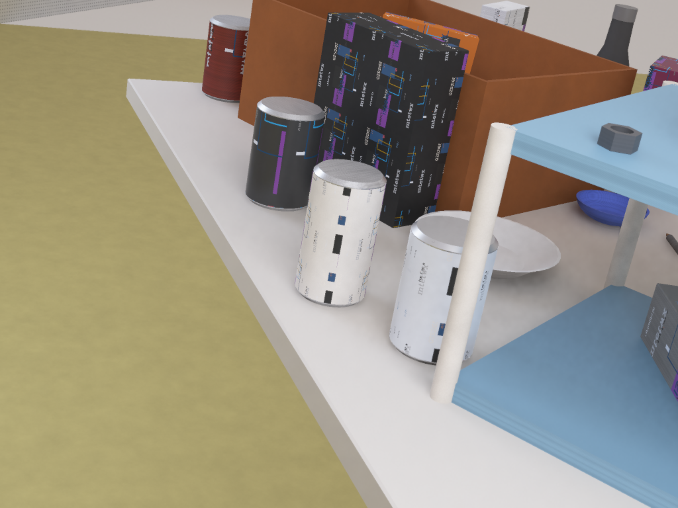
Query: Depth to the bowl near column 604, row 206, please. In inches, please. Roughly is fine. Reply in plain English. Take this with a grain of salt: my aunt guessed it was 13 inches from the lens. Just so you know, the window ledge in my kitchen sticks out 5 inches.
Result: Maybe 53 inches.
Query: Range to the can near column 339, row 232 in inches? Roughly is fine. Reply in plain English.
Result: Depth: 37 inches.
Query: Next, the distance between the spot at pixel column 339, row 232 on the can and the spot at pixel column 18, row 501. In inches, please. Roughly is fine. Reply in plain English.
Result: Roughly 55 inches.
